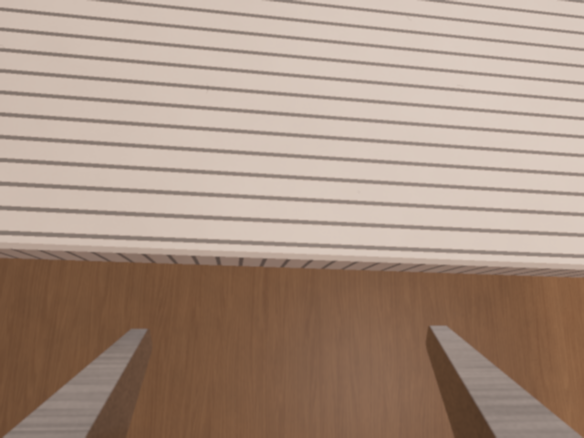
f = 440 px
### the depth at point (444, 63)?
The camera is 20.3 cm from point (444, 63).

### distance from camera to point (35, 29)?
I'd estimate 18.1 cm.

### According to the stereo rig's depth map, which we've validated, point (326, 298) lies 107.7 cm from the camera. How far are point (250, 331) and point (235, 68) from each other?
90 cm

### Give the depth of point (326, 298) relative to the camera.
107.7 cm from the camera.

